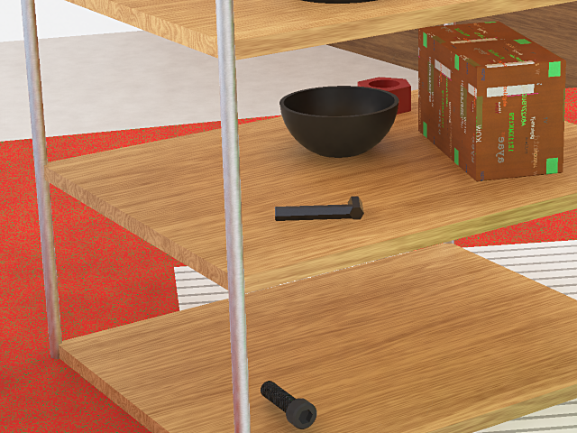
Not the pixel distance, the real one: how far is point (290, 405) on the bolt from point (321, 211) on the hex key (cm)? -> Around 13.2 centimeters
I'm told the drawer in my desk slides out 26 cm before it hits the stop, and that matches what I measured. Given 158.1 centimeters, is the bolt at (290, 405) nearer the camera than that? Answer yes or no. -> Yes
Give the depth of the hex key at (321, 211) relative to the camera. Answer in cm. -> Around 103.5 centimeters
